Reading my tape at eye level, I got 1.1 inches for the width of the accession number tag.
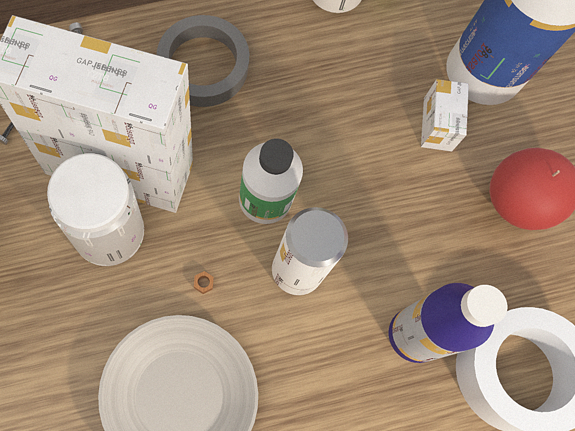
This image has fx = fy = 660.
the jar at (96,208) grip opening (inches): 2.9
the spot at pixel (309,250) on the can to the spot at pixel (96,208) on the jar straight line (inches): 7.2
